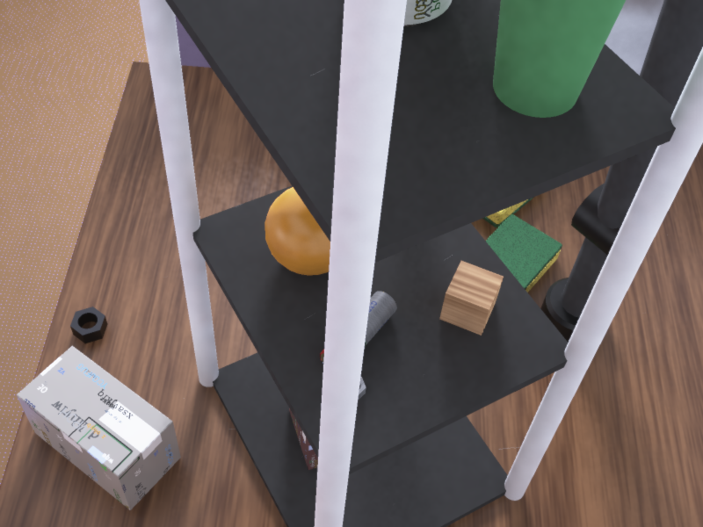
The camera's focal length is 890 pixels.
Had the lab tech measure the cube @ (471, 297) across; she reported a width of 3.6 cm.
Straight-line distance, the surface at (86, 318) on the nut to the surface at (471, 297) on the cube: 47.7 cm.
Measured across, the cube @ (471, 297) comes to 3.6 cm.
